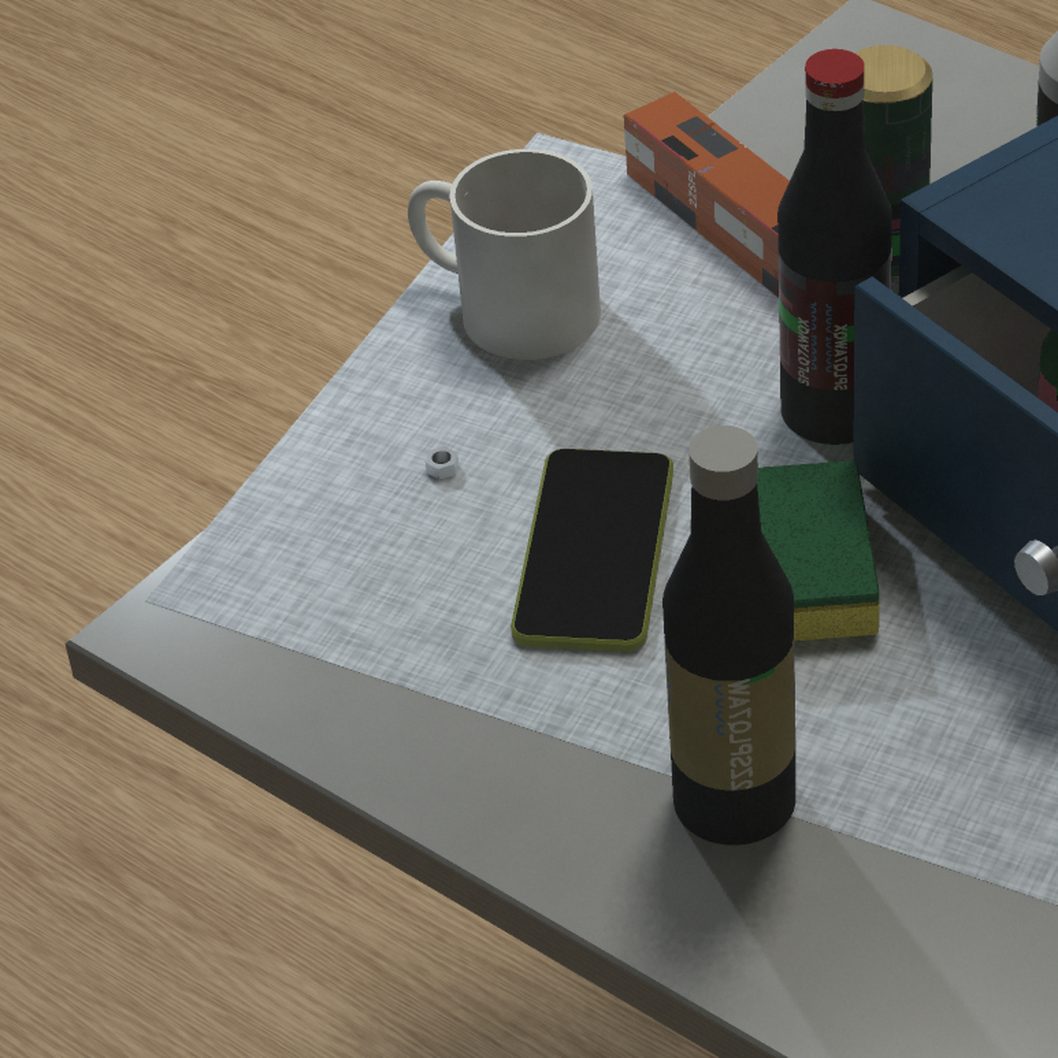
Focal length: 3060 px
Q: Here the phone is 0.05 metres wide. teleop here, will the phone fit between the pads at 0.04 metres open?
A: no
